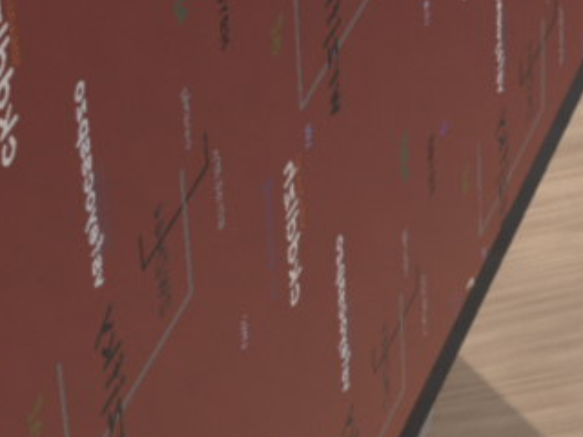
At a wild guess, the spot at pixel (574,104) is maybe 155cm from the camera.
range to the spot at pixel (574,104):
73cm
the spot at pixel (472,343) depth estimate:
91cm
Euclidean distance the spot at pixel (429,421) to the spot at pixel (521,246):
9cm
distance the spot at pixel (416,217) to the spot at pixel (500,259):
8cm
